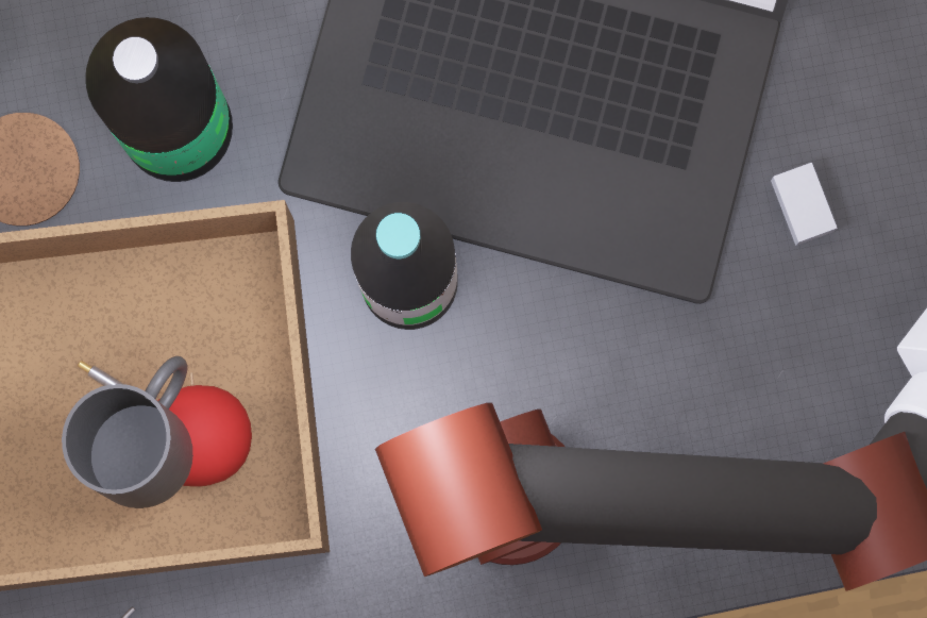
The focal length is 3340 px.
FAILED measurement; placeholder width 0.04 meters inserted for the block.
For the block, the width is 0.03 meters.
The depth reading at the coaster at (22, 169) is 2.62 meters.
